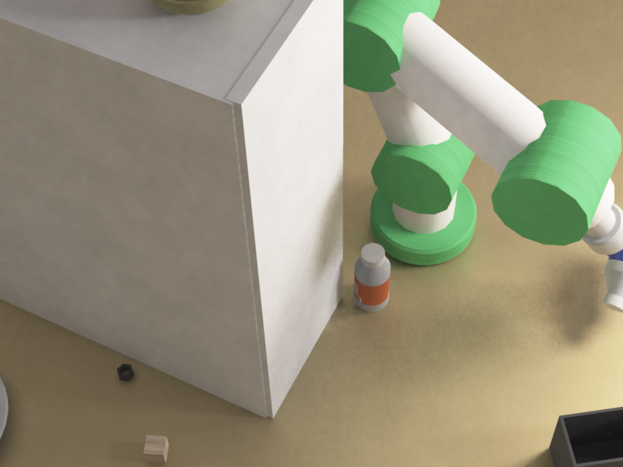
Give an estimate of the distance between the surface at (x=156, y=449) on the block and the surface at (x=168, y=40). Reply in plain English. The segment joining the surface at (x=156, y=449) on the block and the surface at (x=168, y=40) has a length of 0.594 m.
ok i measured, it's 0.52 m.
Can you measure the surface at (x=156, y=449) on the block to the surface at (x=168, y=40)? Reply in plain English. In the real scene, the surface at (x=156, y=449) on the block and the surface at (x=168, y=40) are separated by 0.52 m, point to point.
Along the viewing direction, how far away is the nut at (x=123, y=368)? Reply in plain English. The camera sees the nut at (x=123, y=368) at a depth of 1.4 m.
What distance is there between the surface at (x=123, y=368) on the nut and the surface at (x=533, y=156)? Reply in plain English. As the crow flies, the surface at (x=123, y=368) on the nut to the surface at (x=533, y=156) is 0.529 m.
